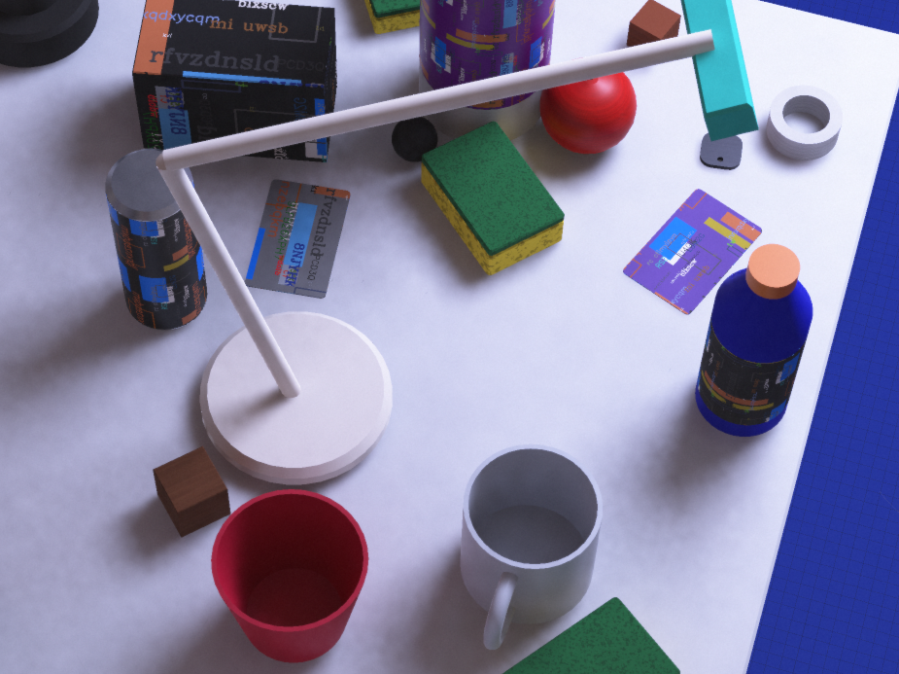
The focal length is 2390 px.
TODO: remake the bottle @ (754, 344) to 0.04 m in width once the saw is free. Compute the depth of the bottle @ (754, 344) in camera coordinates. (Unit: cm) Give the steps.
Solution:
Physical span ≈ 5.7 cm
Opposite edges: (709, 327), (802, 352)
Apparent span = √((802 - 709)² + (352 - 327)²) = 96 px
Depth = focal length × physical span / apparent span = 2390 × 5.7 / 96 = 141.9 cm
